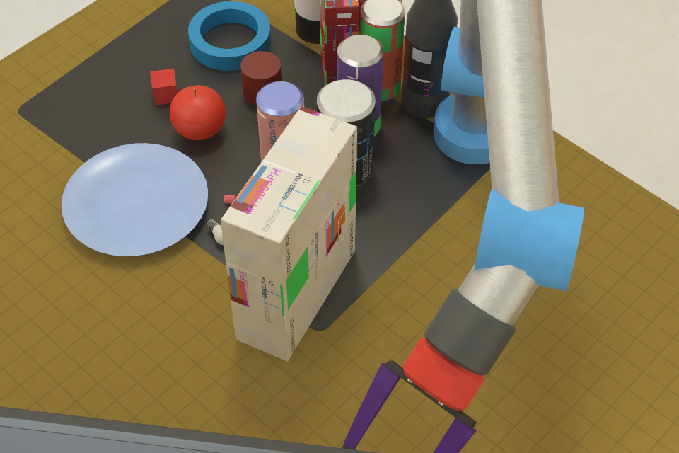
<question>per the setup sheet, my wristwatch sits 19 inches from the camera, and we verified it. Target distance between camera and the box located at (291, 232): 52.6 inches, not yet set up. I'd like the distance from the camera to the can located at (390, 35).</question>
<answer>54.7 inches</answer>
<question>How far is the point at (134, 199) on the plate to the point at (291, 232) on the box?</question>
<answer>13.4 inches</answer>
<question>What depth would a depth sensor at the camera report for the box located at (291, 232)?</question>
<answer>43.3 inches</answer>
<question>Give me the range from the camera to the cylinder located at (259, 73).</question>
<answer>56.8 inches</answer>
